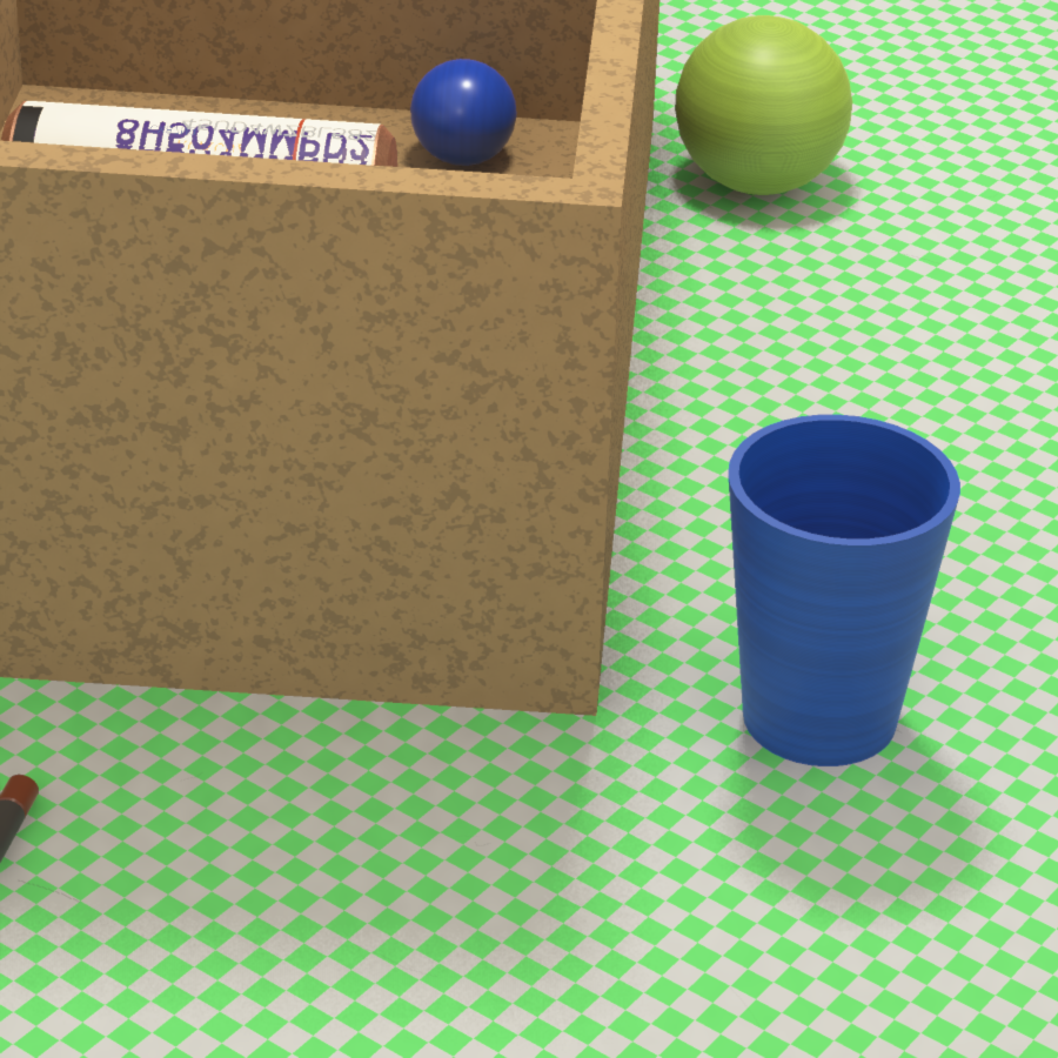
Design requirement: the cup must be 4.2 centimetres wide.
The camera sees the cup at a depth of 83.6 centimetres.
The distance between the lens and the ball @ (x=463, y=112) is 113.1 centimetres.
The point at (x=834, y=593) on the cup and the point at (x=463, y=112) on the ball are 36.3 centimetres apart.
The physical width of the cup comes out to 5.5 centimetres.
